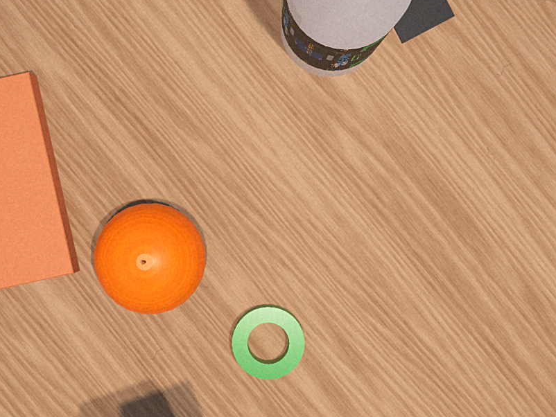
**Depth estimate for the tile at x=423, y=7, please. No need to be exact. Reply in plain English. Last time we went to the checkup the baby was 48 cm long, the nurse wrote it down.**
Approximately 77 cm.

